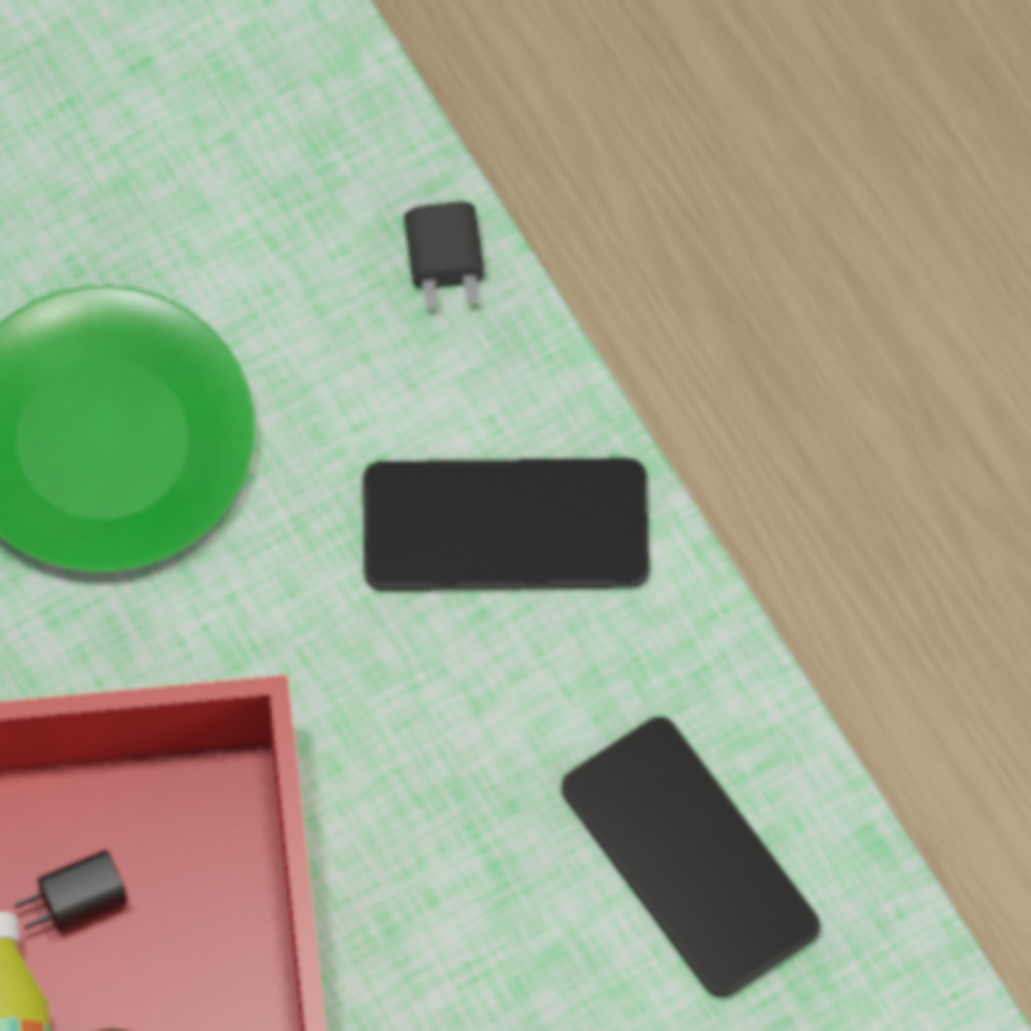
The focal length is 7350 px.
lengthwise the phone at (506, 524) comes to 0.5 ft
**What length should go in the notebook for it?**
0.5 ft.

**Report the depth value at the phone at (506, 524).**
It's 12.9 ft away.

